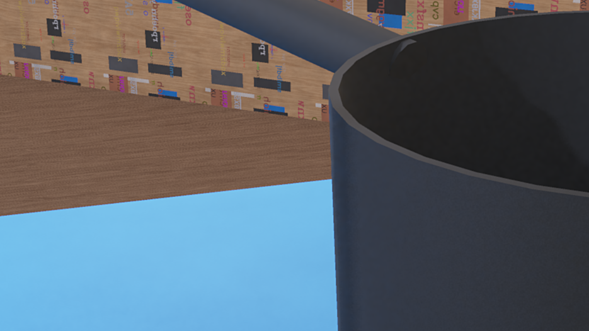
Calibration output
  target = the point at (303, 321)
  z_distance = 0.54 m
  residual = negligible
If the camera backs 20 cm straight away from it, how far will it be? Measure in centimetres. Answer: 74 cm
